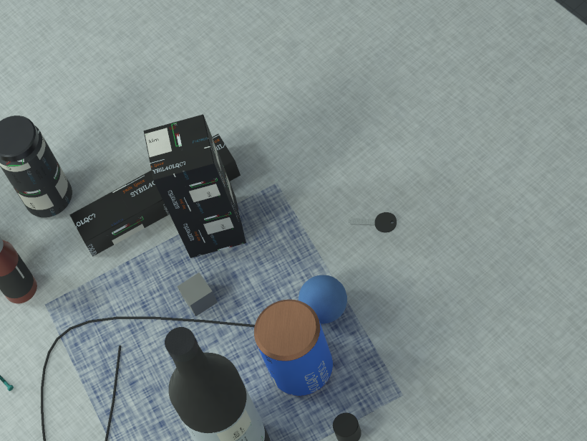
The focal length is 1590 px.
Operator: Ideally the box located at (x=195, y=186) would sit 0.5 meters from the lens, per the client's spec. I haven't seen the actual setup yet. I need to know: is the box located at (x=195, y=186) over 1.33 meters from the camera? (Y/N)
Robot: Y
